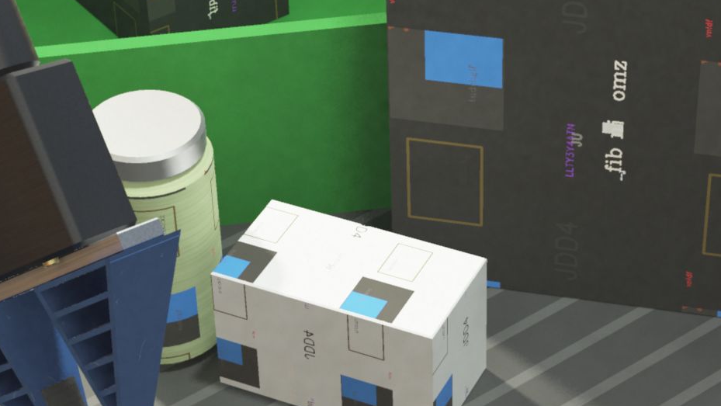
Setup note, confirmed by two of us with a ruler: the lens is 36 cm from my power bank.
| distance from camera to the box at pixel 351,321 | 104.2 cm |
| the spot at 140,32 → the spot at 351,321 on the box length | 34.7 cm |
